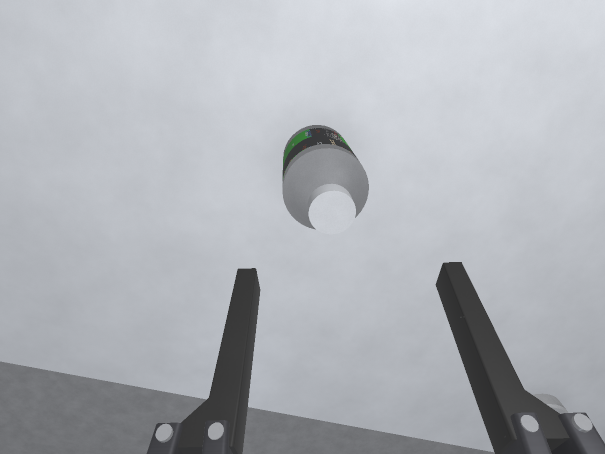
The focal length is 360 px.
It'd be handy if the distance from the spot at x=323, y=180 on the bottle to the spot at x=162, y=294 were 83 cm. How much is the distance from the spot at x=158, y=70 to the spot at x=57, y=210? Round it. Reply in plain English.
Straight-line distance, the spot at x=158, y=70 to the spot at x=57, y=210: 17 cm.
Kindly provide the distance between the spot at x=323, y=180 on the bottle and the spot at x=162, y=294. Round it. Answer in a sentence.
As the crow flies, the spot at x=323, y=180 on the bottle to the spot at x=162, y=294 is 26 cm.
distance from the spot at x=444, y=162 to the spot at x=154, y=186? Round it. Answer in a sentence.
Going straight from the spot at x=444, y=162 to the spot at x=154, y=186 covers 28 cm.
